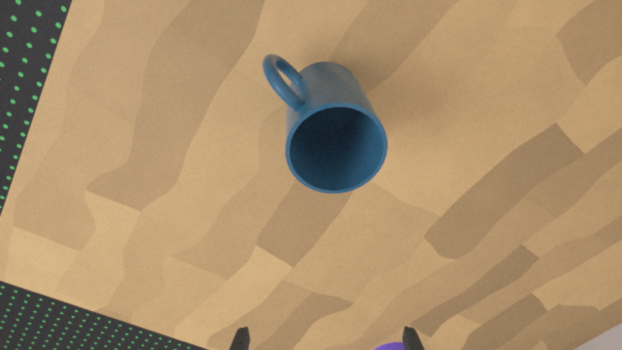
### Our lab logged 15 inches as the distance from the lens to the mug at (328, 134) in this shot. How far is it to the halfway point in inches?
7.5 inches

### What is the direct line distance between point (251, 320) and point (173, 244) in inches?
7.7 inches

